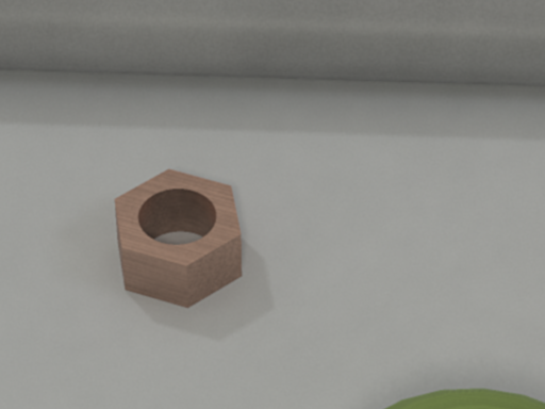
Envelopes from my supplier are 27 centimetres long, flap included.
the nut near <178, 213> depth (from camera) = 51 centimetres
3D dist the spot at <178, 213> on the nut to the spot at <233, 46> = 5 centimetres
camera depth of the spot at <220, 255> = 50 centimetres
